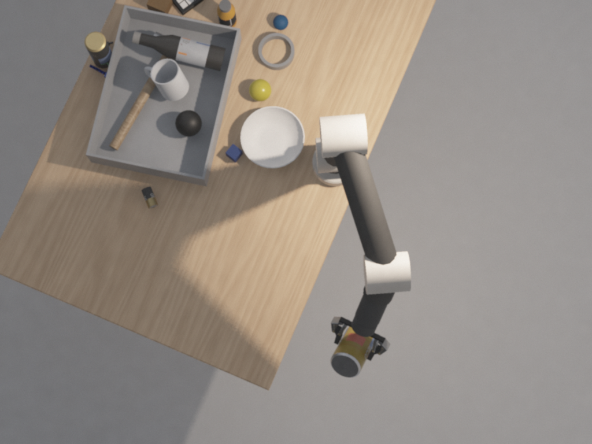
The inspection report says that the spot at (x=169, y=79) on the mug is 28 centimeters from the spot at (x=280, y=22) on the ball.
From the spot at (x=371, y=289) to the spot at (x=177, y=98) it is 68 centimeters.
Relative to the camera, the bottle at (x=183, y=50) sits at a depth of 254 centimeters.
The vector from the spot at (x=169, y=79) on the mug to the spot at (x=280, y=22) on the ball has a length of 28 centimeters.
